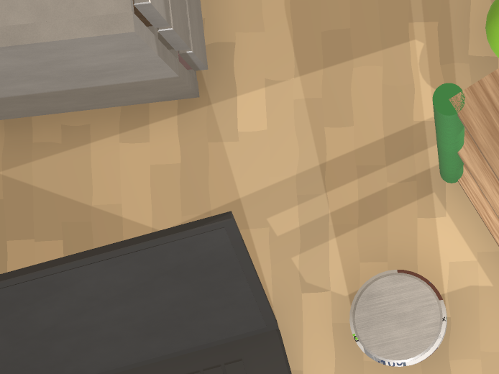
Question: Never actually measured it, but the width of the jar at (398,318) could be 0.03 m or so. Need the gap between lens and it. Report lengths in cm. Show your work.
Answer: Actual size ≈ 8.0 cm
Opposite edges: (349, 318), (446, 318)
Size in pixels = 446 − 349 = 97 px
Focal length ≈ 2590 px
Depth = focal length × actual size / size in pixels = 2590 × 8.0 / 97 = 213.6 cm
